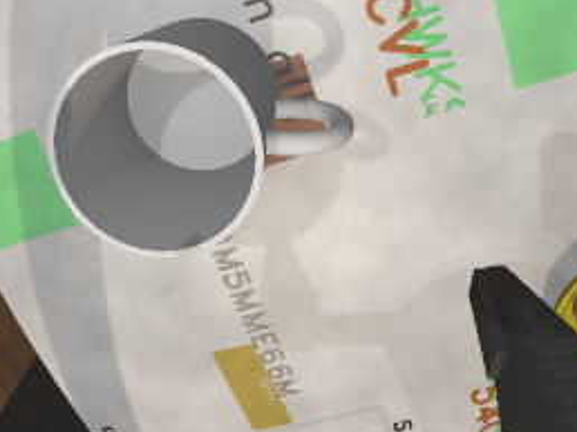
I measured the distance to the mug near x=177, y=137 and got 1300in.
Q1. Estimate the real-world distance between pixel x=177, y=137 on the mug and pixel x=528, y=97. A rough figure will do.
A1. around 8in

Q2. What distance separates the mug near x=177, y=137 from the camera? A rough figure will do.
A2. 1300in can't be right. It looks like about 12in.

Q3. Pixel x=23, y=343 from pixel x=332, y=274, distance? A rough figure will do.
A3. around 25in

